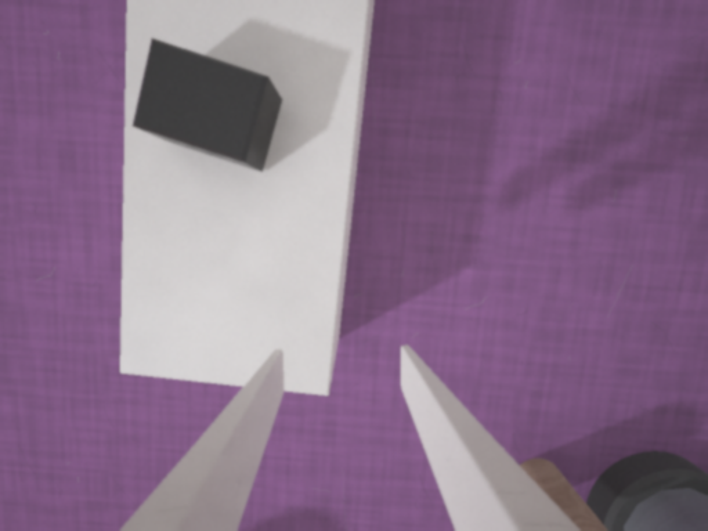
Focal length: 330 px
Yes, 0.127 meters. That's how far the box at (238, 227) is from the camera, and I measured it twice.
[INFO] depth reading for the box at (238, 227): 0.127 meters
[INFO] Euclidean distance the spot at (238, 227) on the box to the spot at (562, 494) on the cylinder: 0.223 meters
